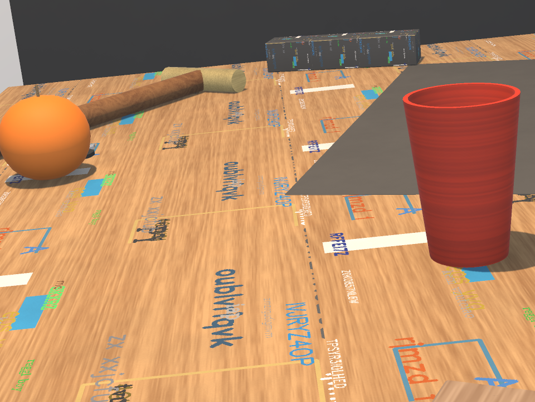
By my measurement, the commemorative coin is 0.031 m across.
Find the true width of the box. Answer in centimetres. 4.2 cm
